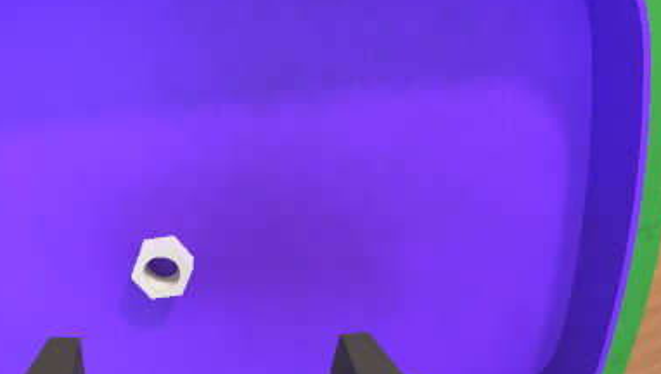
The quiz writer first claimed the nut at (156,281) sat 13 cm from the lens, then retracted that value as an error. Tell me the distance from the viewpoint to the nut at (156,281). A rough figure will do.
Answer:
15 cm.
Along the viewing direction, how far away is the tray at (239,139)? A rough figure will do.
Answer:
15 cm.
